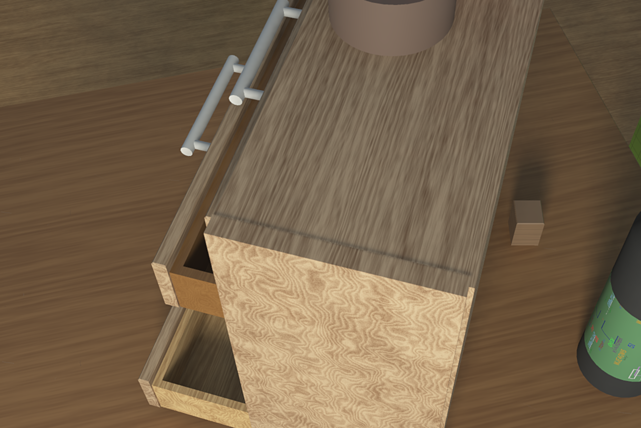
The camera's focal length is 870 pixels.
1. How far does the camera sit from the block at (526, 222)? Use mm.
Approximately 996 millimetres.
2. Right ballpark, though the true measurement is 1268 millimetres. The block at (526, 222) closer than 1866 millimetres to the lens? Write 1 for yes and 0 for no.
1
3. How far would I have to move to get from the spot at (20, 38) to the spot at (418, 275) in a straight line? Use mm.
Straight line: 2680 millimetres.
